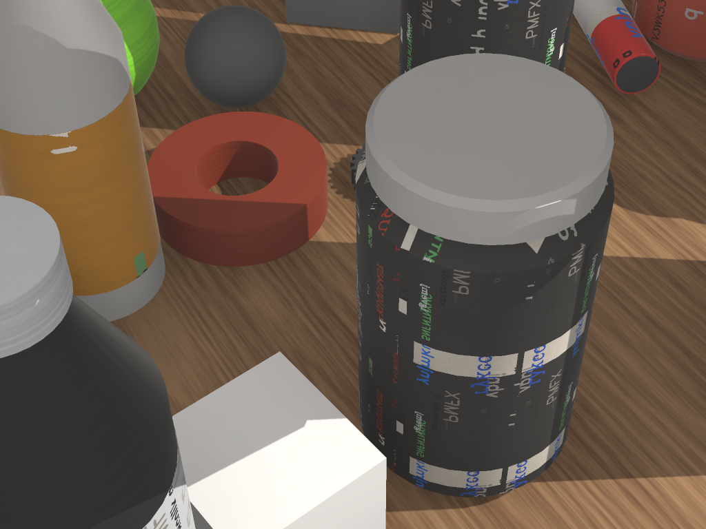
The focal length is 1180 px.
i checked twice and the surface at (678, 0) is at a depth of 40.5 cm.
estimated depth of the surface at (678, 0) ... 40.5 cm
